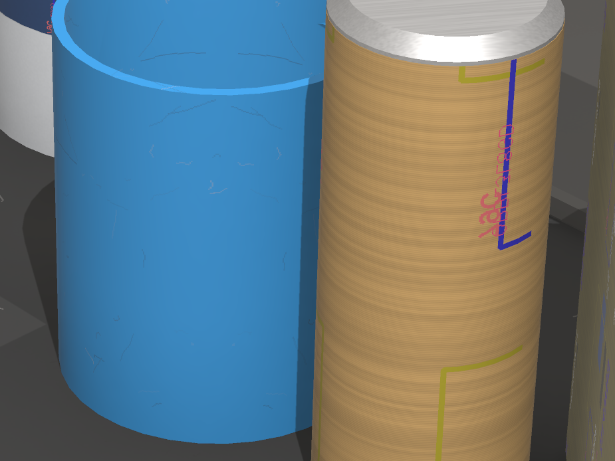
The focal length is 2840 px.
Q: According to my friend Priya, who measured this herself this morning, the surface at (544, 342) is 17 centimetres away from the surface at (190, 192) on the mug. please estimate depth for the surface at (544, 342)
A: 100.5 centimetres
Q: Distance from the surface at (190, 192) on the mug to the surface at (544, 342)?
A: 17 centimetres
